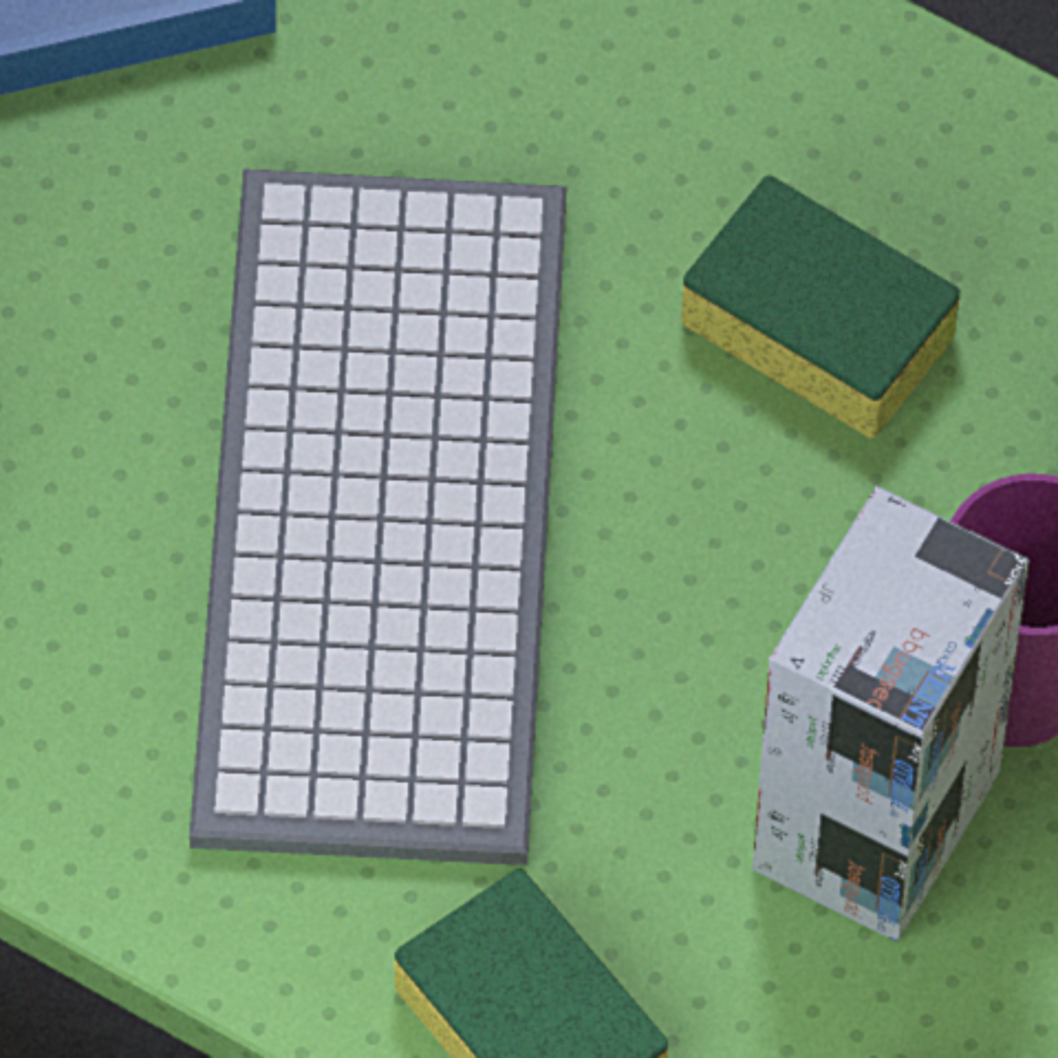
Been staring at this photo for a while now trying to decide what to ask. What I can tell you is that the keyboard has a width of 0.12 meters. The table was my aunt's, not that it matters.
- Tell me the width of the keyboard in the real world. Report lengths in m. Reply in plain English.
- 0.12 meters, going by the figure you gave.
